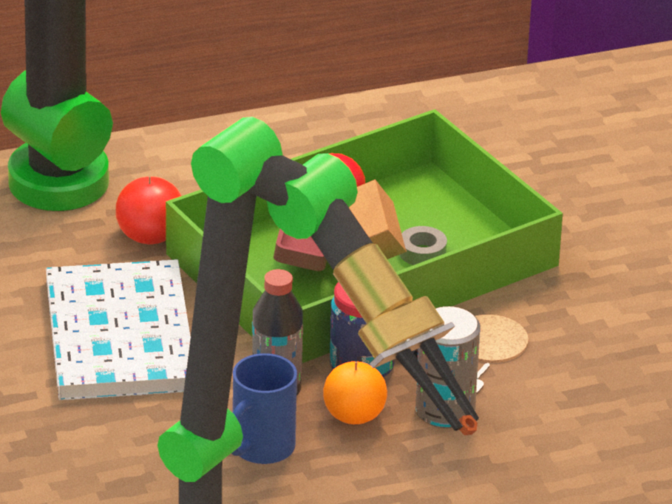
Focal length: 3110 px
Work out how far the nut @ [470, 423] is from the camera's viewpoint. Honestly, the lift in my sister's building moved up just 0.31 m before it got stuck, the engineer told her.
Maybe 2.86 m.
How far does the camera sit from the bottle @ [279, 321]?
The bottle @ [279, 321] sits about 3.37 m away.
